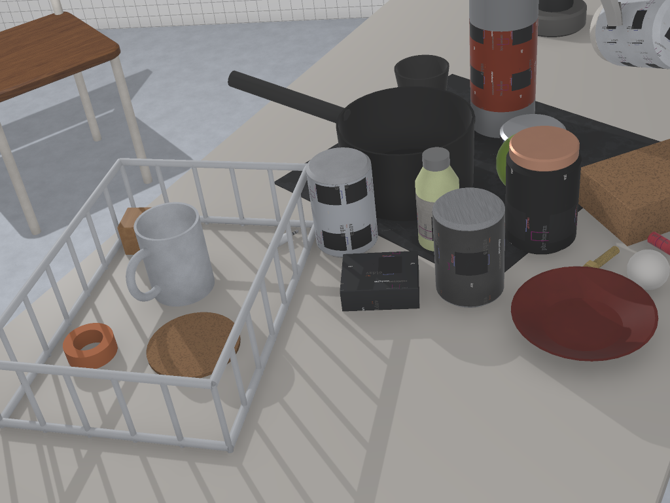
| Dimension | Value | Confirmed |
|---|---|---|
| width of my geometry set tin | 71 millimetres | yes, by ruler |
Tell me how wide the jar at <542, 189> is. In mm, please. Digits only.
78
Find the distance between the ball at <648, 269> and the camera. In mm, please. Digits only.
930
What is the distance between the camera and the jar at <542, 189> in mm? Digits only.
961
